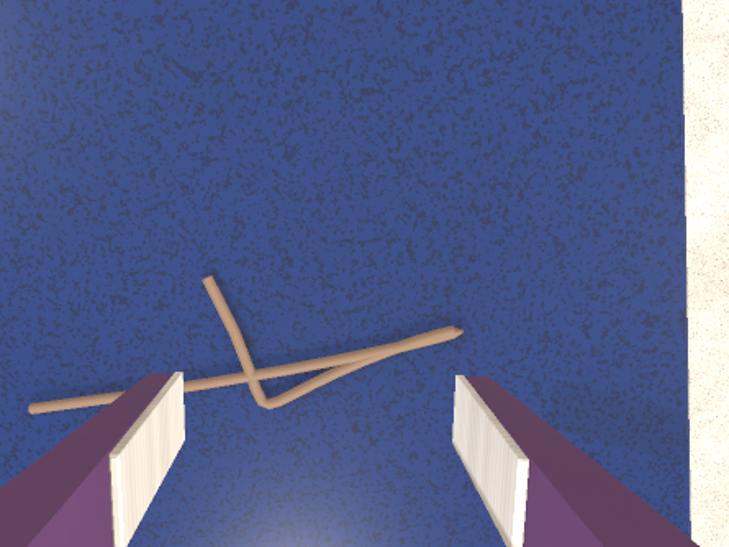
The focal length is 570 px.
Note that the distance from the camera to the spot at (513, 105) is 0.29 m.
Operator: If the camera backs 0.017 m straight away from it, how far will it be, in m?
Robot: 0.307 m
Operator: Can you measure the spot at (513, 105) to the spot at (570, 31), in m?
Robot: 0.042 m
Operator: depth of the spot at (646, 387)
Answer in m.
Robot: 0.325 m
